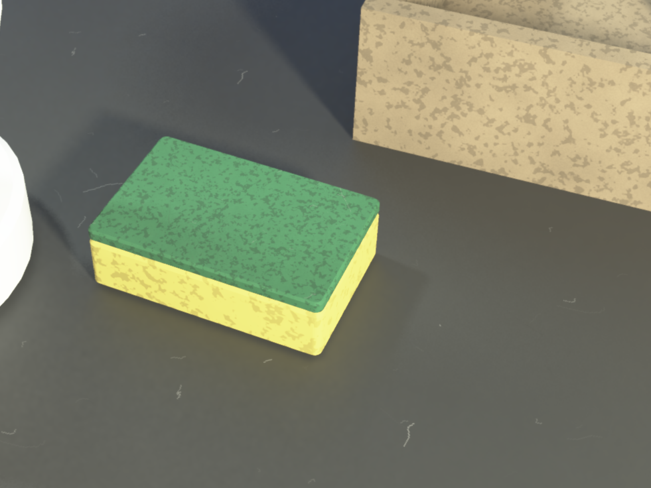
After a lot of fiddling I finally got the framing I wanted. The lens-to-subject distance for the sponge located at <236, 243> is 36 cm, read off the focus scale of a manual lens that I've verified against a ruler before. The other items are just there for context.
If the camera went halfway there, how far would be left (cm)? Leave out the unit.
18
